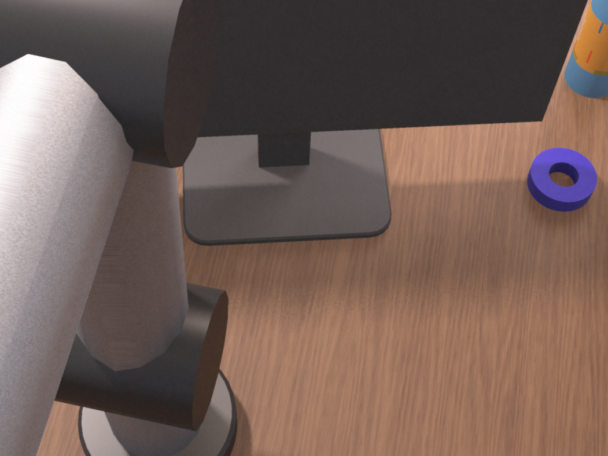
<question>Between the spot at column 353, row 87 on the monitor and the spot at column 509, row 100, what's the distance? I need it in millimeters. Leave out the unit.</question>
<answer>162</answer>
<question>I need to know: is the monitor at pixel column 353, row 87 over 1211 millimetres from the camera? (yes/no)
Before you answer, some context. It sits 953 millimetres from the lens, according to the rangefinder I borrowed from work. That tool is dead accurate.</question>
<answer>No</answer>
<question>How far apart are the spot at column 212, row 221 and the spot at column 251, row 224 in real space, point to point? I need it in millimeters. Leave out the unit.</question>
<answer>41</answer>
